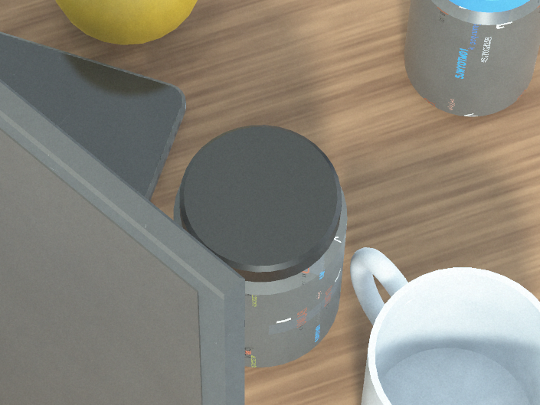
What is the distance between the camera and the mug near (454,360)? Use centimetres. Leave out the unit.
117.7
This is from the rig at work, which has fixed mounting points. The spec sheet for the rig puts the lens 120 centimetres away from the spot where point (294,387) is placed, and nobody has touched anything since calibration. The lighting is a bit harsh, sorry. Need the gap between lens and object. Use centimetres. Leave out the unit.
120
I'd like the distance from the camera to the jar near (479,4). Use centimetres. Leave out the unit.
115.8
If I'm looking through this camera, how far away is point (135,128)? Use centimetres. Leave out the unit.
124.7
